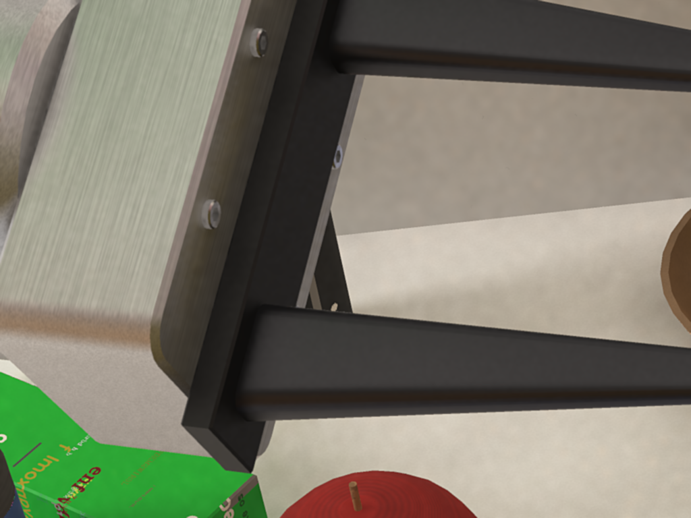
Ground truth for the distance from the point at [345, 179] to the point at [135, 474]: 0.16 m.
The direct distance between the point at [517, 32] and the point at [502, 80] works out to 0.008 m.
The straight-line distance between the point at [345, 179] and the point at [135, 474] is 0.16 m.
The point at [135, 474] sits 0.706 m from the camera.
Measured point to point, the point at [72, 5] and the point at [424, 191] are 0.467 m apart.
